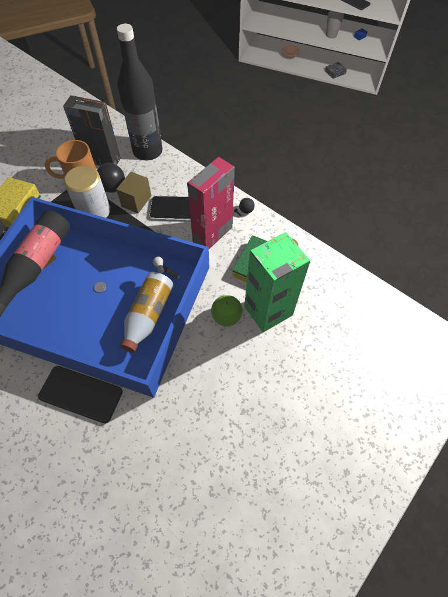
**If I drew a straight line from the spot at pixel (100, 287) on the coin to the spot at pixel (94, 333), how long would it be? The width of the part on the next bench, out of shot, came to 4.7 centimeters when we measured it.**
10.5 centimeters.

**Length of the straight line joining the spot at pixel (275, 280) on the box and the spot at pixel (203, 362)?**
23.9 centimeters.

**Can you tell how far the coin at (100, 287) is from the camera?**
90.2 centimeters.

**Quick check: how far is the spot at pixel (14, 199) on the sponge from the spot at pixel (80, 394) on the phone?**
48.1 centimeters.

